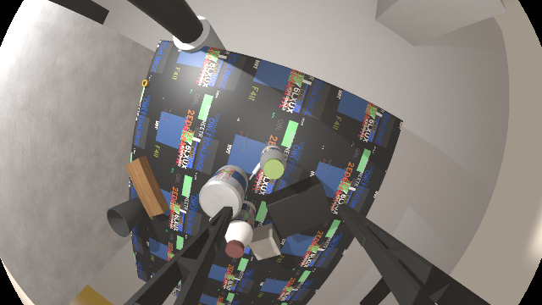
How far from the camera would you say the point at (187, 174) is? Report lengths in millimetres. 382
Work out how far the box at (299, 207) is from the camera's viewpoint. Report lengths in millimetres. 339
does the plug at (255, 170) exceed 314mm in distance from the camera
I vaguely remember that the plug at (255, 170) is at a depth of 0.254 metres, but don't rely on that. Yes.
